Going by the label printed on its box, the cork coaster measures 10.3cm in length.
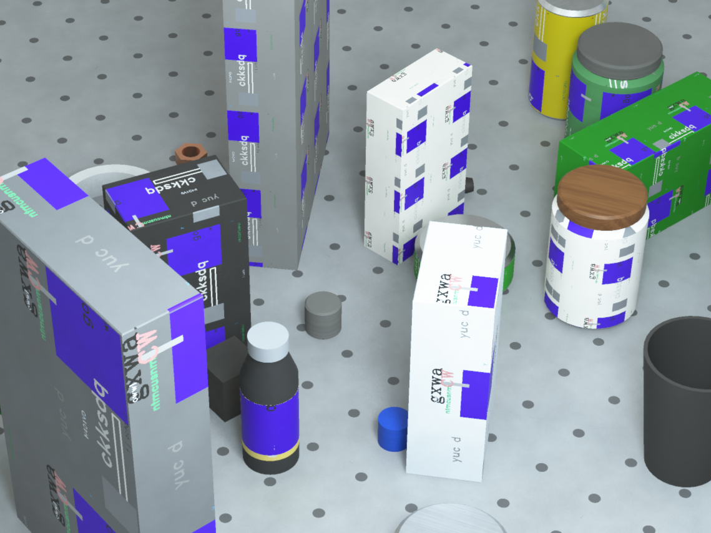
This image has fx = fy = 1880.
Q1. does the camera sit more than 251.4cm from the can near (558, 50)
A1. no

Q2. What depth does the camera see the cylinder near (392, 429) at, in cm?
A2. ~142.3cm

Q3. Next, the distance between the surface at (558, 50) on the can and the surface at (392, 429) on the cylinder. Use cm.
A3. ~46.7cm

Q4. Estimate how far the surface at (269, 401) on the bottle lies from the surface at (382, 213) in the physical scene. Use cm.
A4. ~27.5cm

